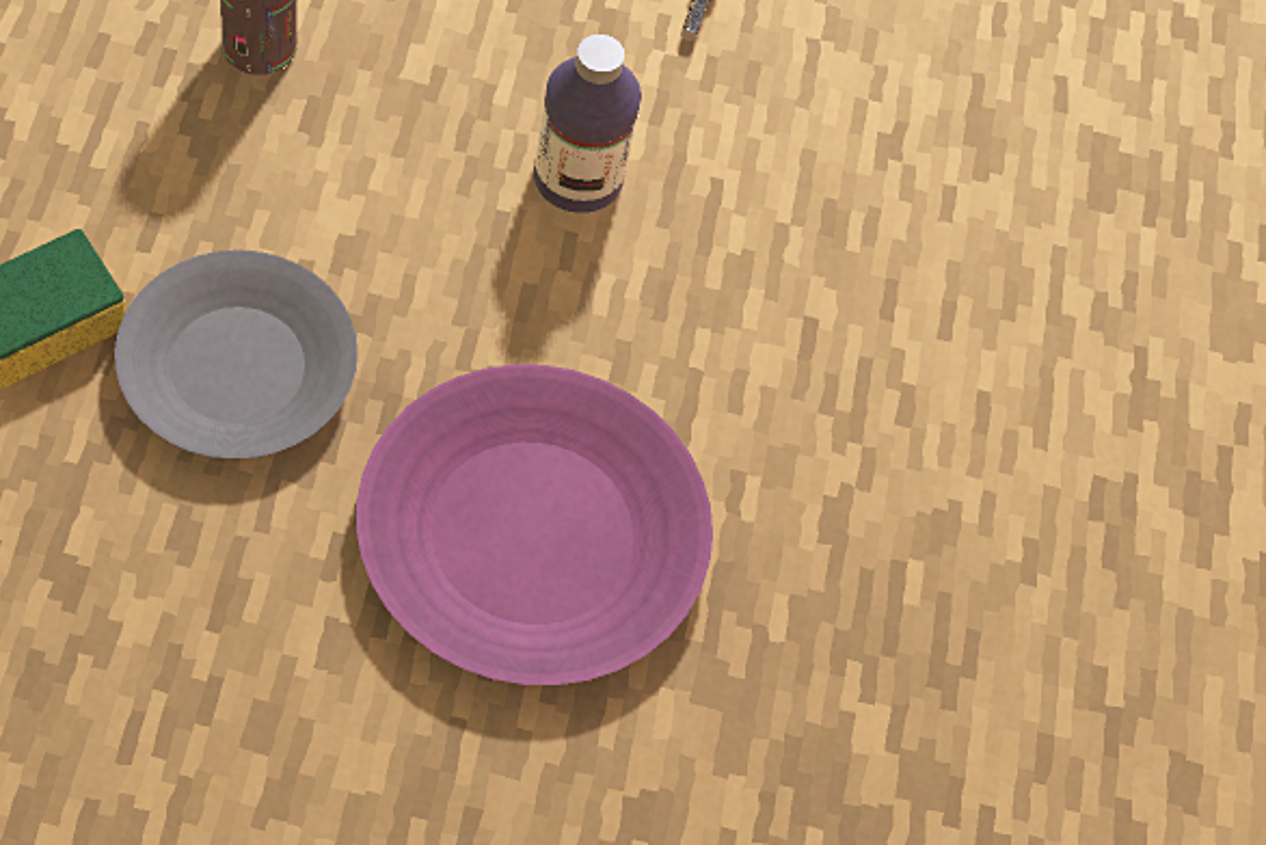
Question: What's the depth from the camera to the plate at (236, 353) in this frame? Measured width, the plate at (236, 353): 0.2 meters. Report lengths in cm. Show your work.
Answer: Physical size: about 20.0 cm (as stated)
Opposite edges: (115, 354), (357, 354)
Apparent size = 357 - 115 = 242 px
Focal length: about 2300 px
Distance = focal length * physical size / apparent size = 2300 * 20.0 / 242 = 190.1 cm
